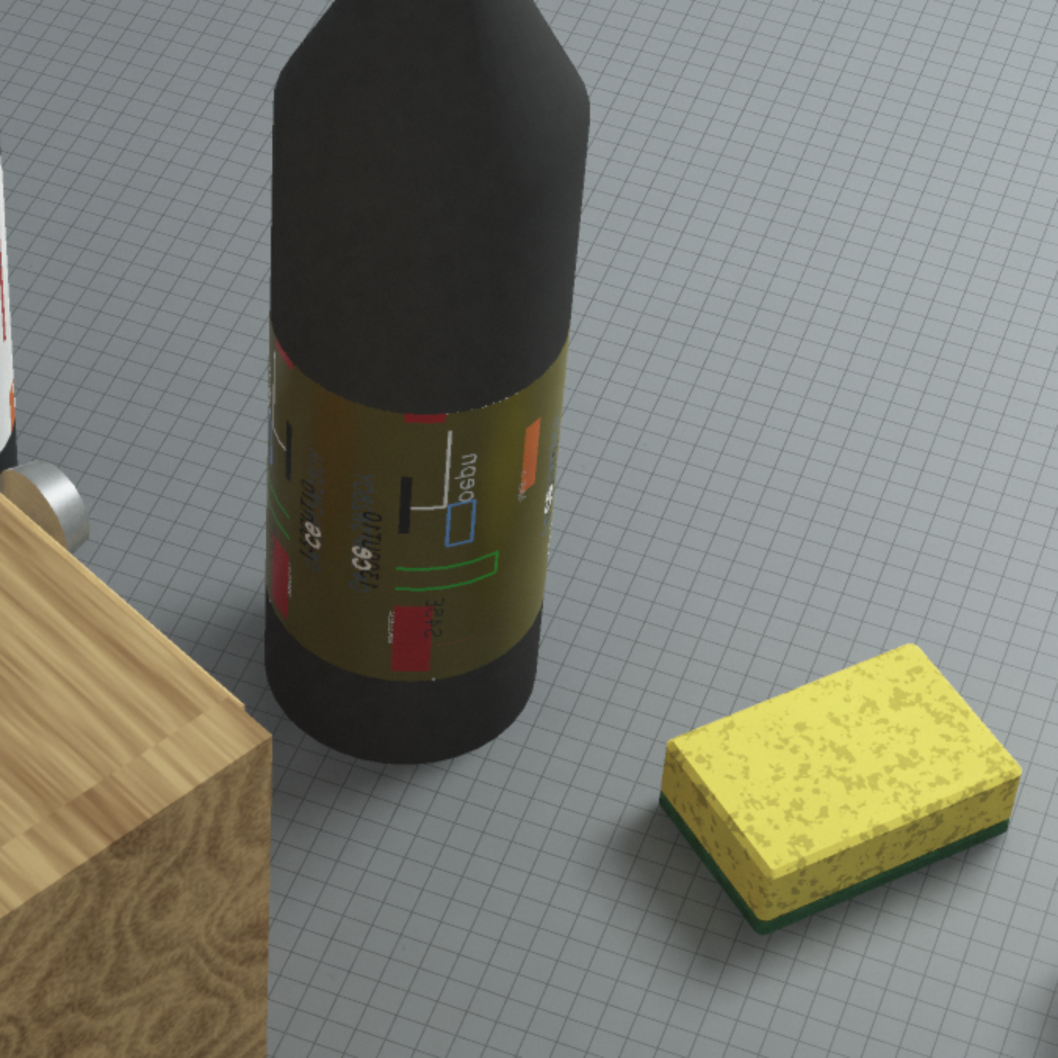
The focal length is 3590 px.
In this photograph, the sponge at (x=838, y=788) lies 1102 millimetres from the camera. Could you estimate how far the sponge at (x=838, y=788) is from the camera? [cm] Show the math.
Distance ≈ 110.2 cm (as stated)
No estimate is needed, so the answer is 110.2 cm.
